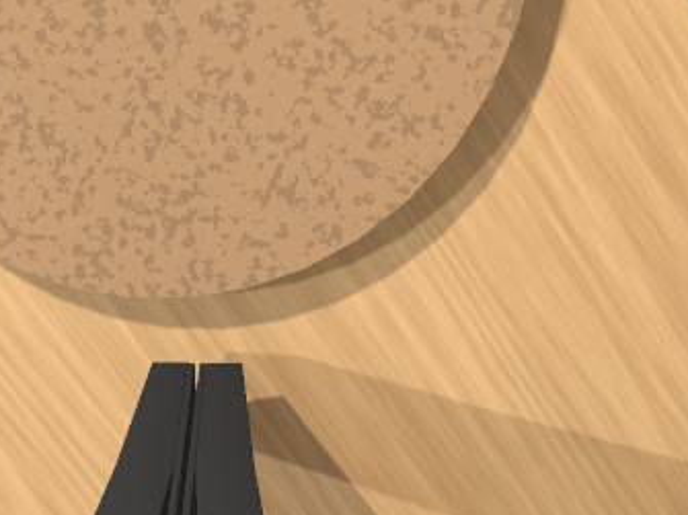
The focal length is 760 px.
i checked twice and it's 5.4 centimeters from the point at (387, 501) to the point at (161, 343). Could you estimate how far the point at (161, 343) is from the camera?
14.6 centimeters.
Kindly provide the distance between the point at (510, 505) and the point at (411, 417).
2.6 centimeters.
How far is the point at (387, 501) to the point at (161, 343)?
5.4 centimeters.
